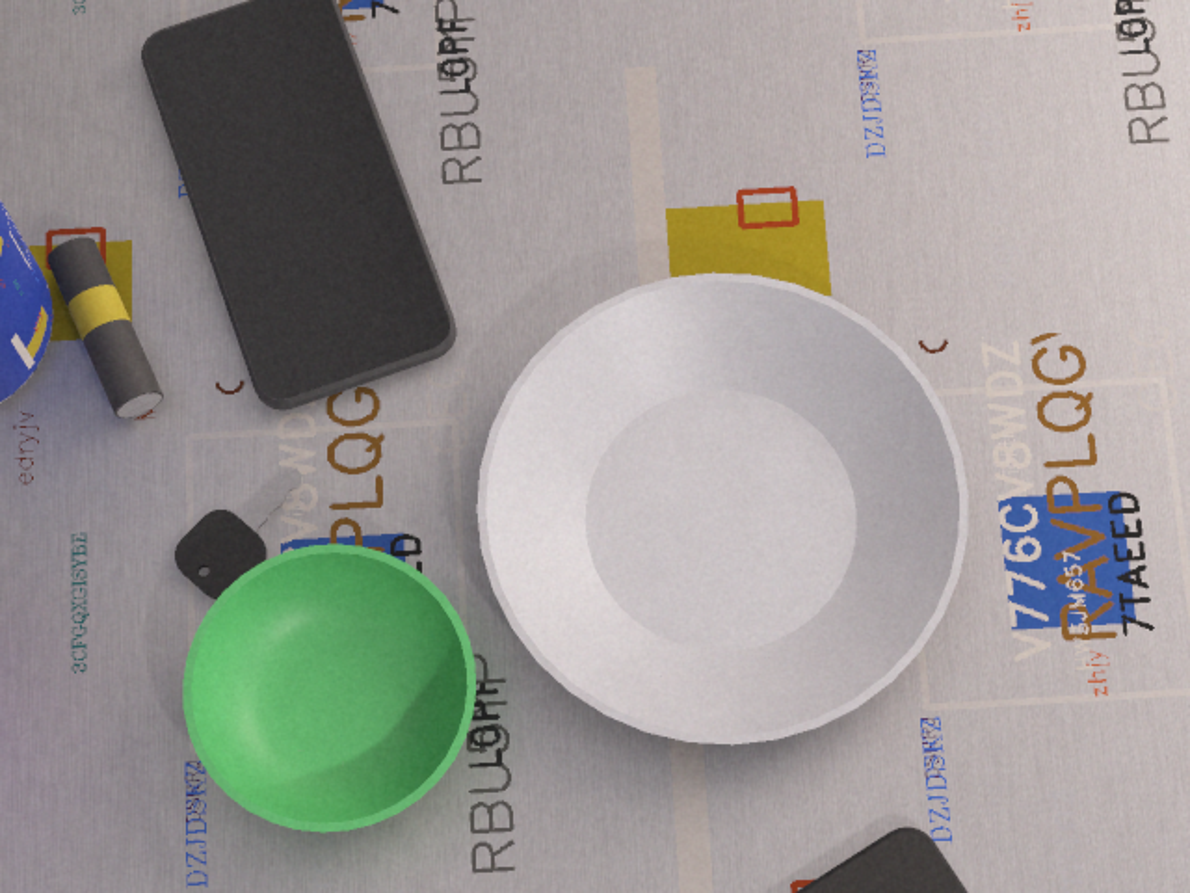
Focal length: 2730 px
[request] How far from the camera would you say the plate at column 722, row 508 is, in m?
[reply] 0.951 meters
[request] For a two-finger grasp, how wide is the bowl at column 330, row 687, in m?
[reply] 0.097 meters
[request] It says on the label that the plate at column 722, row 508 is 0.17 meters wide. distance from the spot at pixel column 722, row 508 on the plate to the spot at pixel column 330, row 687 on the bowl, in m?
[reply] 0.152 meters
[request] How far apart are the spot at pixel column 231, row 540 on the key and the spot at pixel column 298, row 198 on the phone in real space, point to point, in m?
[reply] 0.131 meters
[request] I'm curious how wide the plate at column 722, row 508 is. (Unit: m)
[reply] 0.17 meters
